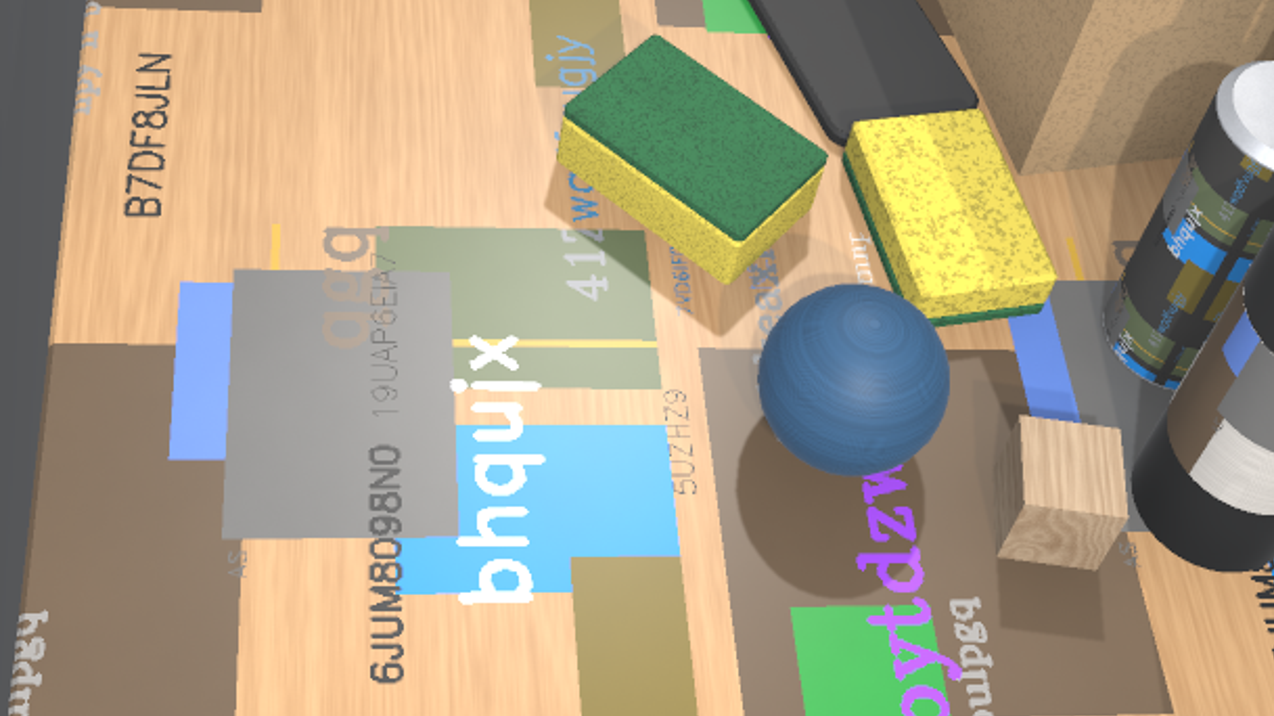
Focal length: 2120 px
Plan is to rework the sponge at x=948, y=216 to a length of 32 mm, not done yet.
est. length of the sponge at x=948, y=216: 88 mm.
